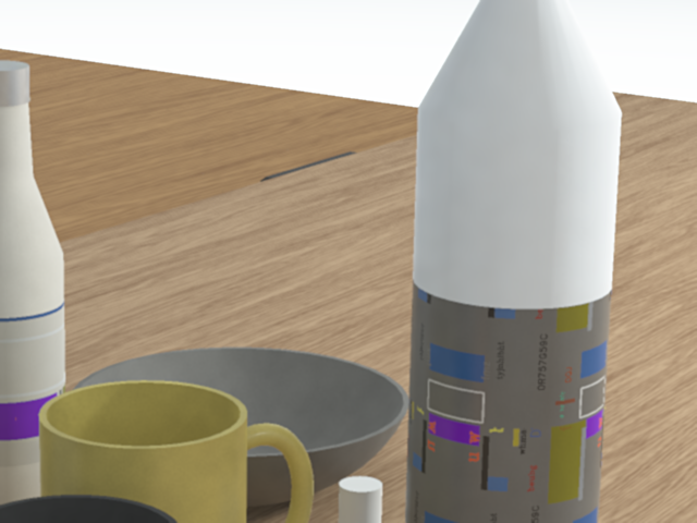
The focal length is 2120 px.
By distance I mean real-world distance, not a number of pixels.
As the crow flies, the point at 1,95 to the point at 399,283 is 22 inches.
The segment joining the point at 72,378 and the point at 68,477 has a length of 16 inches.
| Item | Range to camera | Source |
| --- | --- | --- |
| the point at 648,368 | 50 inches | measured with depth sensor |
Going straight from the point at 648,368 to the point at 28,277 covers 18 inches.
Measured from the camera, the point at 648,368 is 50 inches away.
